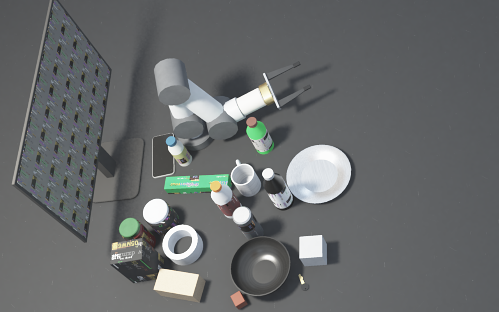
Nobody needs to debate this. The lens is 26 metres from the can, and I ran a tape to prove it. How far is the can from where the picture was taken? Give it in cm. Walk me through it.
26 metres can't be right, so I'll go by the picture.
Physical size: about 5.2 cm
Edges: (240, 229), (255, 218)
Size in pixels = sqrt((255 - 240)^2 + (229 - 218)^2) = 19 px
Focal length: about 730 px
Depth = focal length * physical size / size in pixels = 730 * 5.2 / 19 = 199.8 cm
